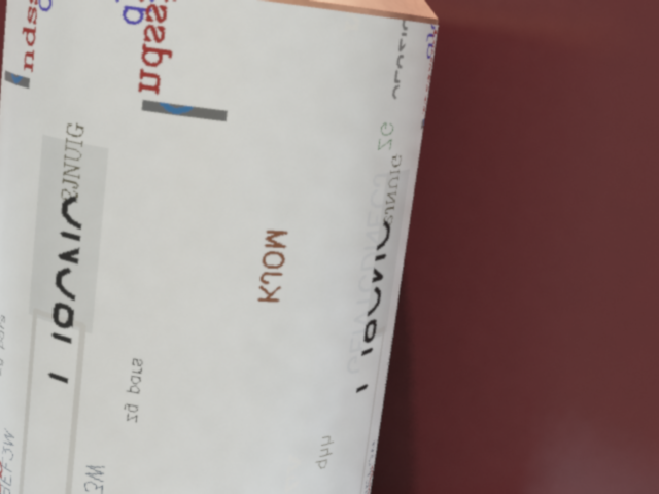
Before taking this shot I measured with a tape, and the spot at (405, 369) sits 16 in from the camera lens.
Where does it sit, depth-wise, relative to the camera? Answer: 16 in.
